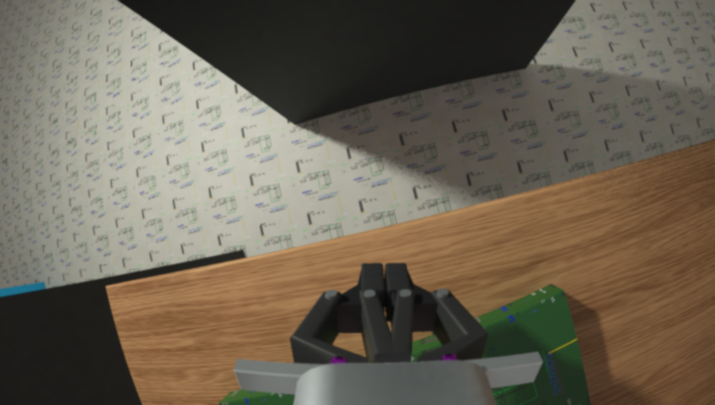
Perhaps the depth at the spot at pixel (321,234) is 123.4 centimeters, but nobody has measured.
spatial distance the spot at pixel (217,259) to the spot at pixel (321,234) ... 31.2 centimeters
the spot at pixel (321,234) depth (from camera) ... 104.2 centimeters
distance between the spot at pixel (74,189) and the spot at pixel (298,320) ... 158.3 centimeters
